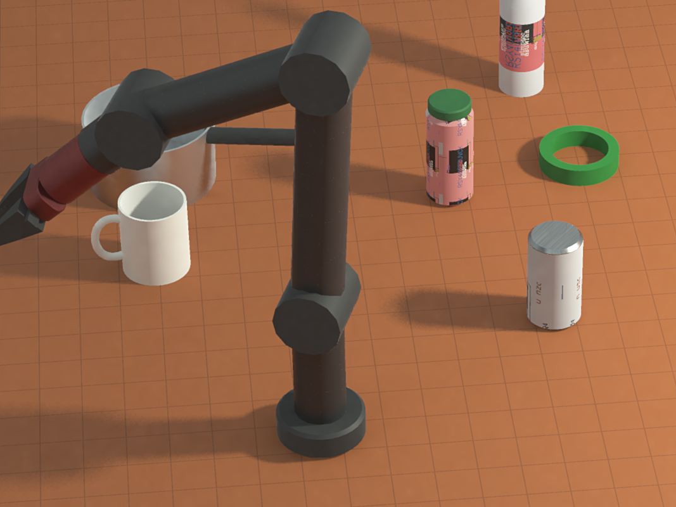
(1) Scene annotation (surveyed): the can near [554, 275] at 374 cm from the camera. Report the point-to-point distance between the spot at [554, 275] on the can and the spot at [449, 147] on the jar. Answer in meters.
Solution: The distance from the spot at [554, 275] on the can to the spot at [449, 147] on the jar is 0.28 meters.
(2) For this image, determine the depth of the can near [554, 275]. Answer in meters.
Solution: The can near [554, 275] sits 3.74 meters from the camera.
